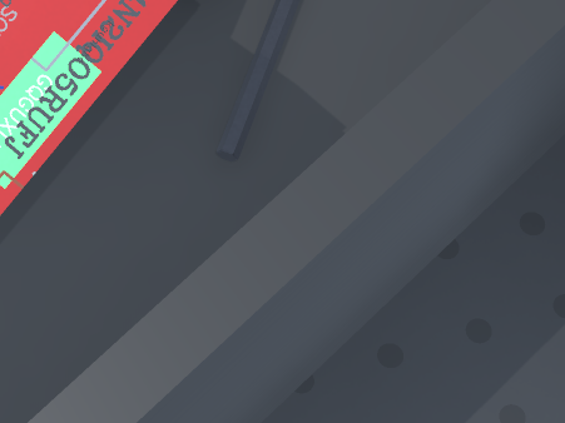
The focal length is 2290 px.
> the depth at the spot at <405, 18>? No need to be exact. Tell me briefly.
46 cm.
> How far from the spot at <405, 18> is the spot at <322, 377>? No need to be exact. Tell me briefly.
8 cm or so.
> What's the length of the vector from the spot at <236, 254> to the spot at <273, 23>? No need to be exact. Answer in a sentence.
I get 10 cm.
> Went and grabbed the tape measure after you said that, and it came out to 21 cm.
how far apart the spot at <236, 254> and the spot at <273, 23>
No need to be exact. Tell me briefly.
21 cm, going by the figure you gave.
